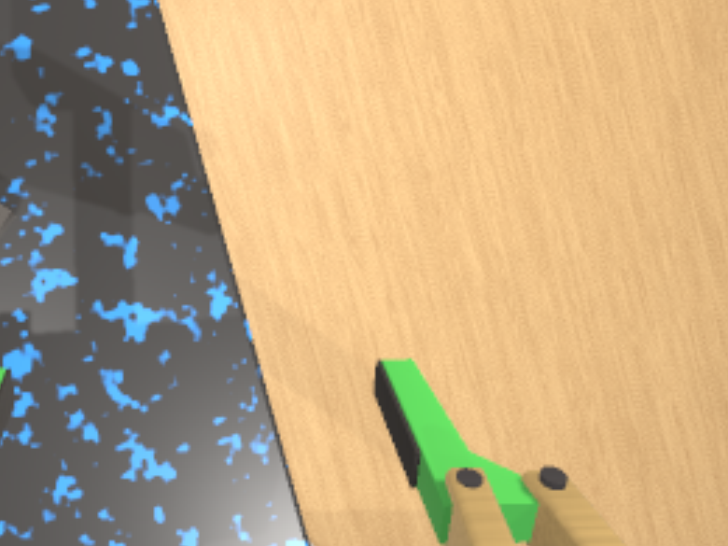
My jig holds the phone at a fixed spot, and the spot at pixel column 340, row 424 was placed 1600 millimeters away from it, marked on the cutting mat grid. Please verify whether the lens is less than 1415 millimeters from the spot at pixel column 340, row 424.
No
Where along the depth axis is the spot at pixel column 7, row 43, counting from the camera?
252 millimeters
